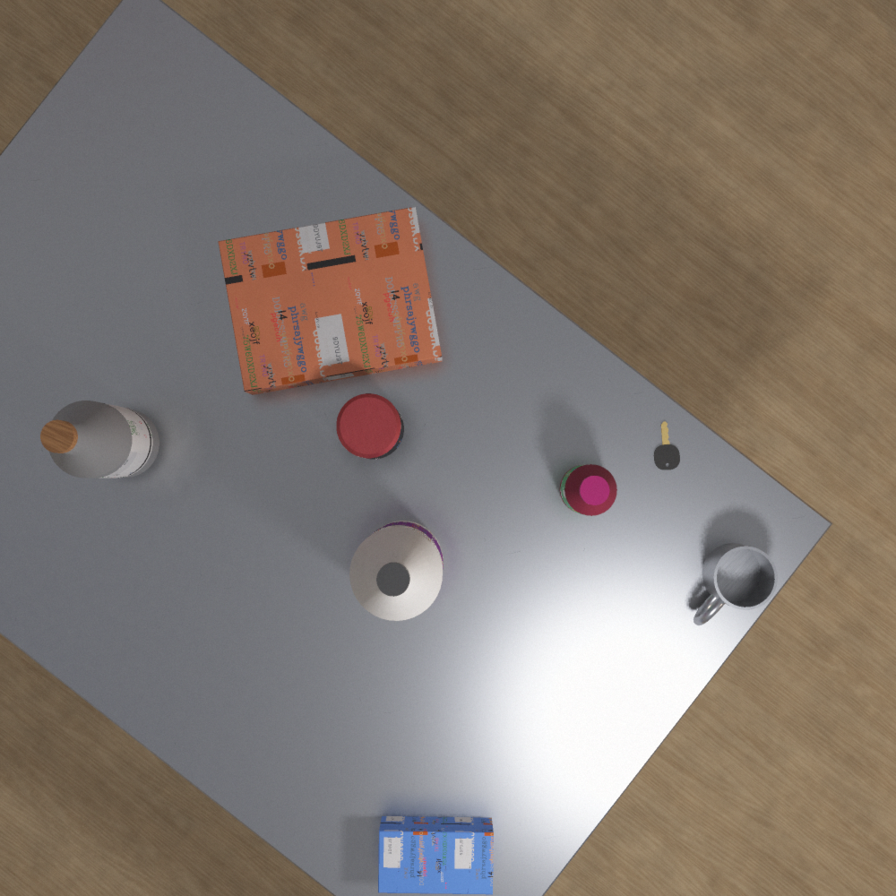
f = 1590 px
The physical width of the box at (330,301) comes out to 0.21 m.
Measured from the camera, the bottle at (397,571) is 1.42 m away.
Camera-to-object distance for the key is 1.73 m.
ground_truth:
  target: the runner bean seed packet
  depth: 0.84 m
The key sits 1.73 m from the camera.
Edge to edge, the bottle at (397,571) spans 0.09 m.
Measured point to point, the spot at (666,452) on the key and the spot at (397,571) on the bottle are 0.43 m apart.
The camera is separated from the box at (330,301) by 1.66 m.
